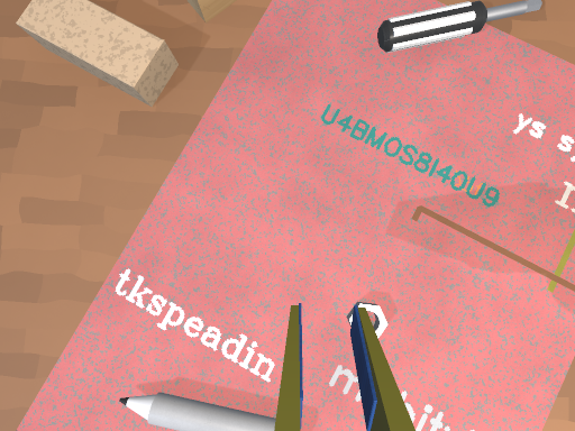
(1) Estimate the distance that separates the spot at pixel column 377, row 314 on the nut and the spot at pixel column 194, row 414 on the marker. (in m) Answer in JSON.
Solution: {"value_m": 0.114}
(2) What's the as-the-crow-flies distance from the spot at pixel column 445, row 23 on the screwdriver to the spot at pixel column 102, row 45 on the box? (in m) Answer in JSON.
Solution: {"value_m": 0.204}
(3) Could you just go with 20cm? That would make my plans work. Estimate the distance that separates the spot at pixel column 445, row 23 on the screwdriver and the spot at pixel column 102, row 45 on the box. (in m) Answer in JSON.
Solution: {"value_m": 0.204}
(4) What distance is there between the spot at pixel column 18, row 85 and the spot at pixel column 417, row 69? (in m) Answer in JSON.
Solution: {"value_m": 0.263}
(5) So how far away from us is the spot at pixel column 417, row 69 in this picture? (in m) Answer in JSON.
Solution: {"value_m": 0.228}
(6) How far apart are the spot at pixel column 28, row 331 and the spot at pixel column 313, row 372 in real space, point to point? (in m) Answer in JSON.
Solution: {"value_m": 0.174}
